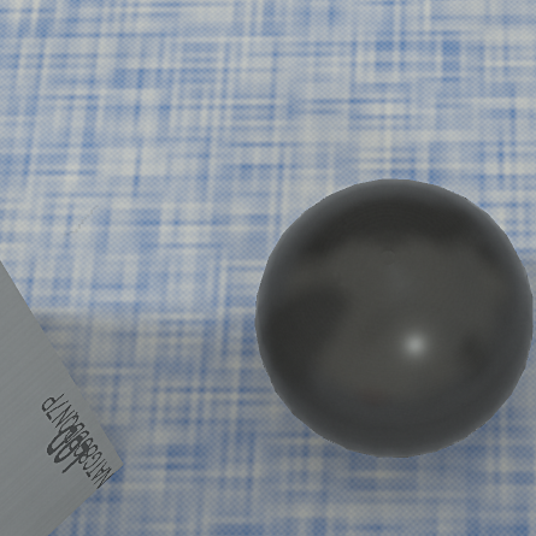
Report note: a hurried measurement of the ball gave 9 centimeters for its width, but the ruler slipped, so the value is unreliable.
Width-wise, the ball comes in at 6 centimeters.
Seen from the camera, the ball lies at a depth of 36 centimeters.
